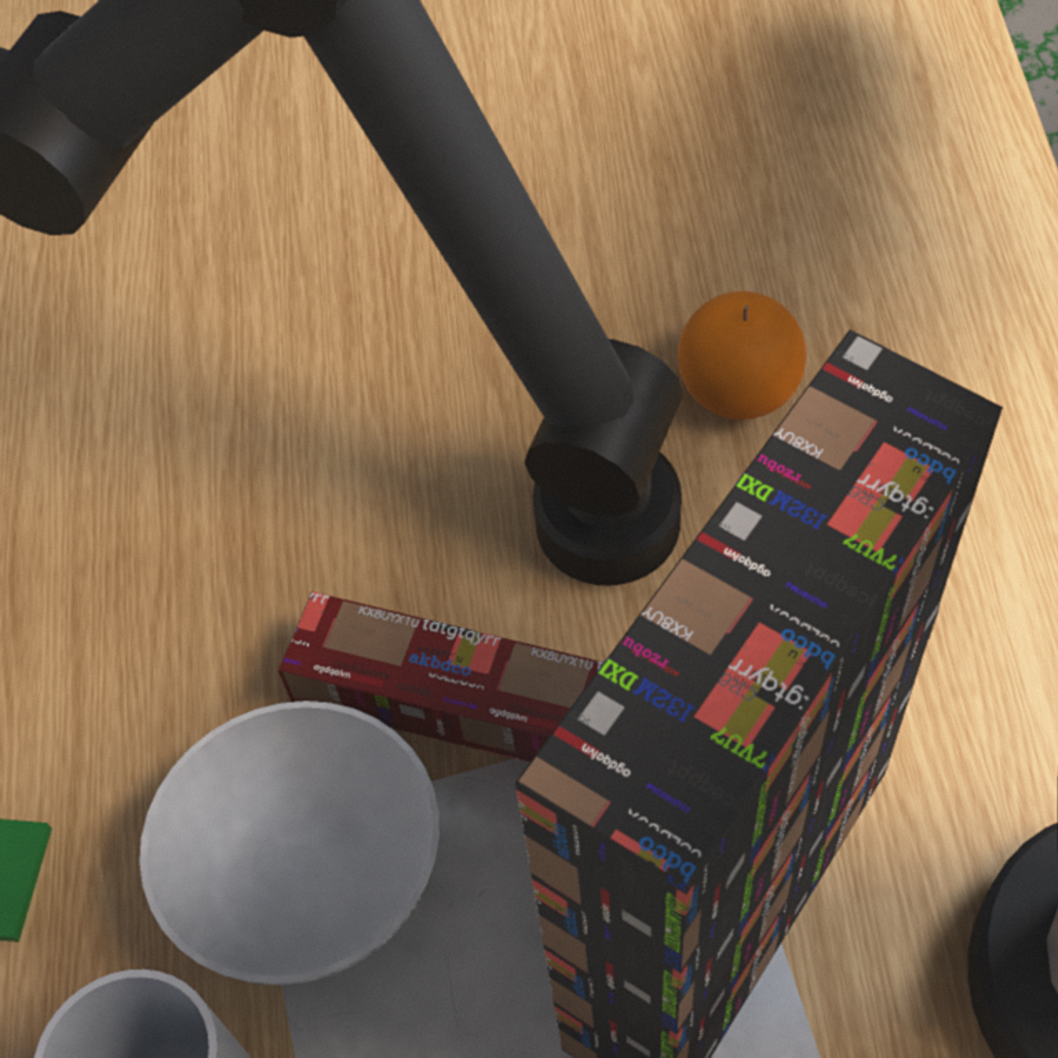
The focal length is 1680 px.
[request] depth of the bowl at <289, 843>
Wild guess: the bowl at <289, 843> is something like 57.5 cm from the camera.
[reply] About 78.4 cm.
